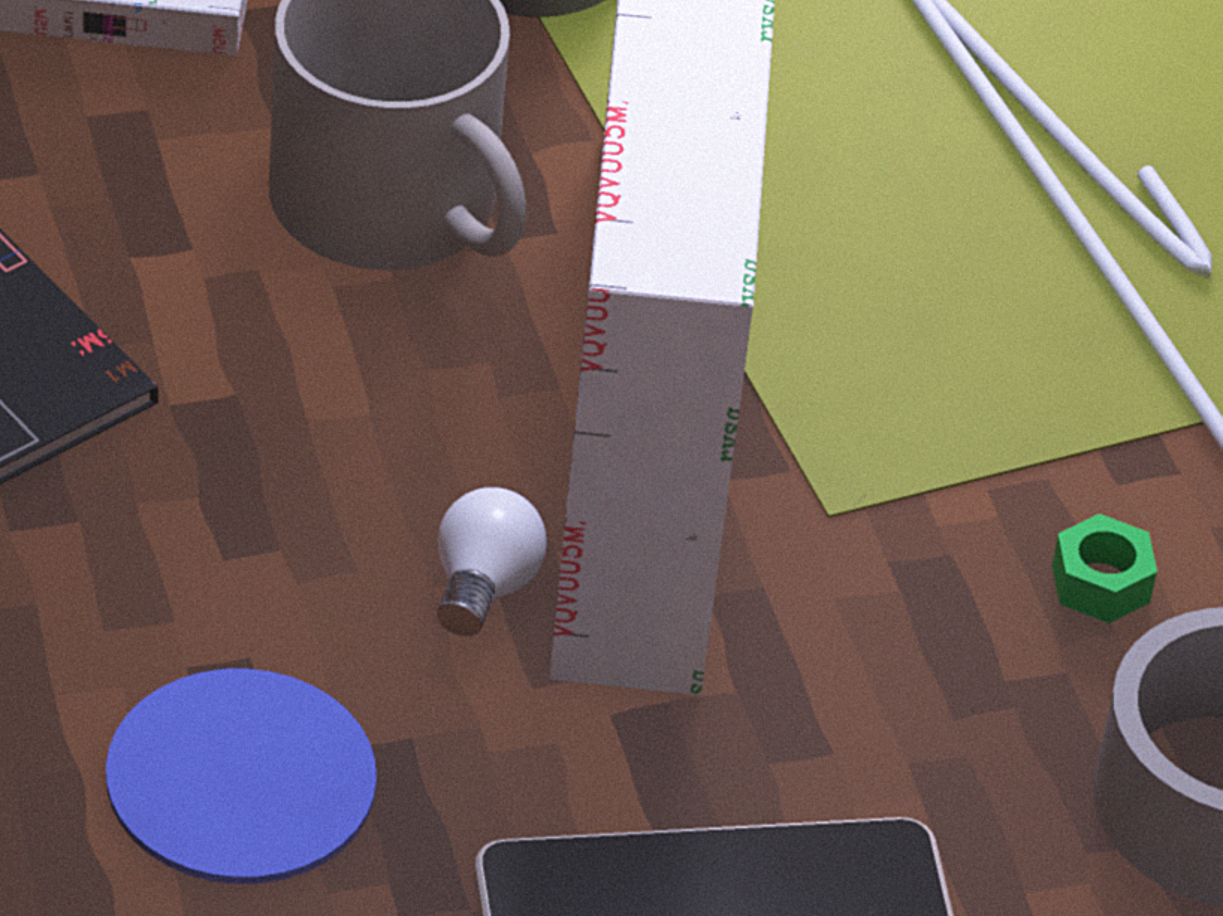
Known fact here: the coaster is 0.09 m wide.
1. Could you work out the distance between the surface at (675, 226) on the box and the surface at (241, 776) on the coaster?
0.24 m
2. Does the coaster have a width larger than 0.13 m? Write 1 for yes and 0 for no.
0
